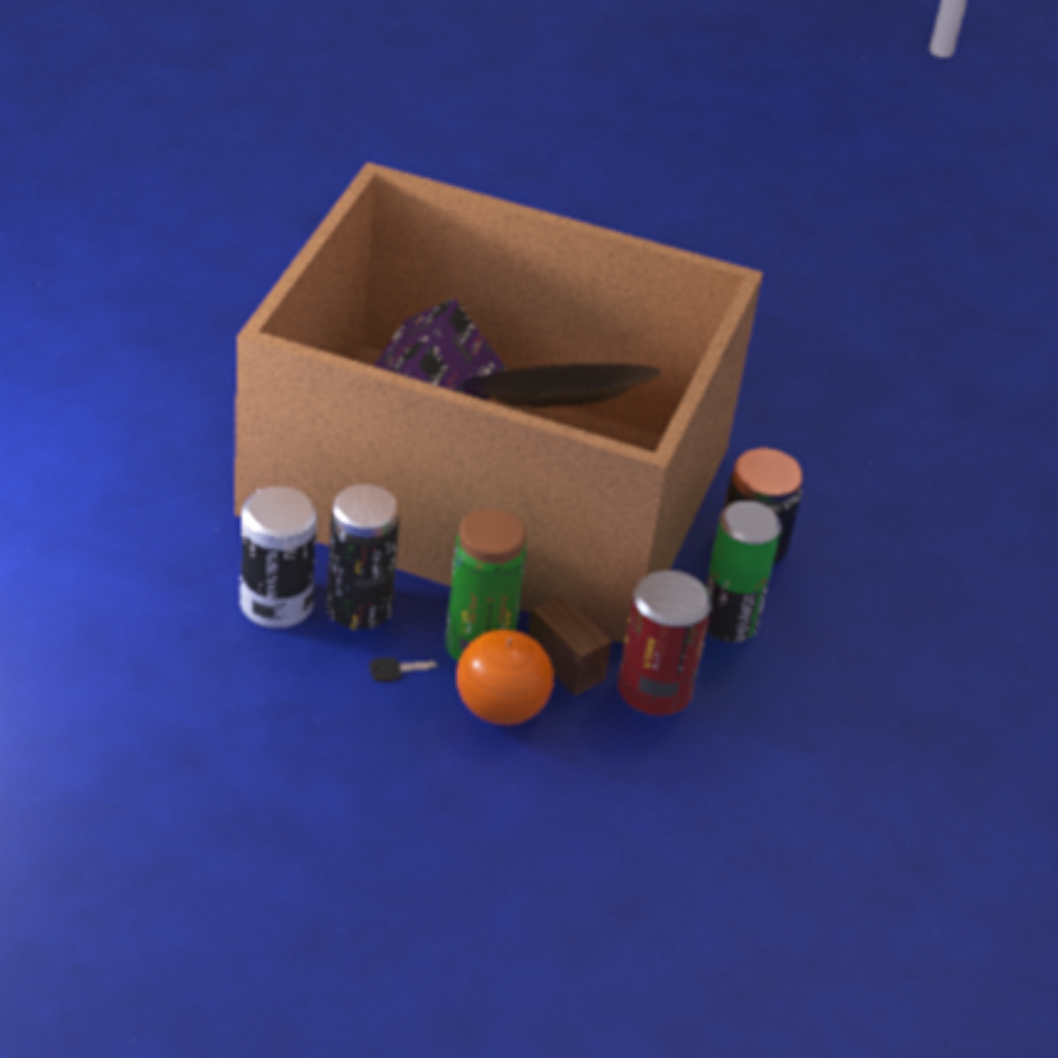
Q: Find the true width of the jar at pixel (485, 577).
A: 0.2 feet
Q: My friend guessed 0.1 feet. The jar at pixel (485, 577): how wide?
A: 0.2 feet
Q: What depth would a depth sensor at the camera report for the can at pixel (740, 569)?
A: 6.9 feet
